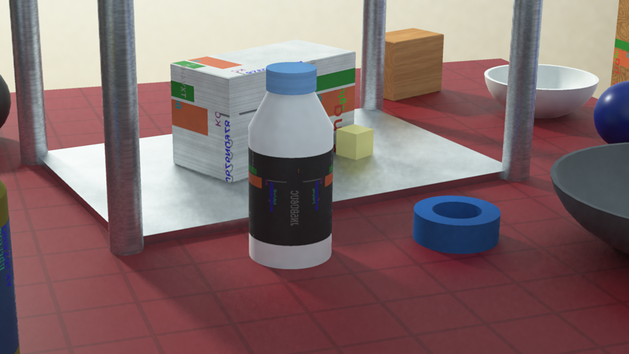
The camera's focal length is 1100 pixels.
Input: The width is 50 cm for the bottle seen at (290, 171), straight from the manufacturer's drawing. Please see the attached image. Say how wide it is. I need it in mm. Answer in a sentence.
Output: Roughly 50 millimetres. The 50 cm figure must have the wrong number or unit.
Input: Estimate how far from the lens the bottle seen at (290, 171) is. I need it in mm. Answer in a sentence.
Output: It's 640 millimetres away.
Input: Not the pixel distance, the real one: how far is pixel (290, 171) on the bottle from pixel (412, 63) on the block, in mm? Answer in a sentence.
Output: I'd say 435 millimetres.
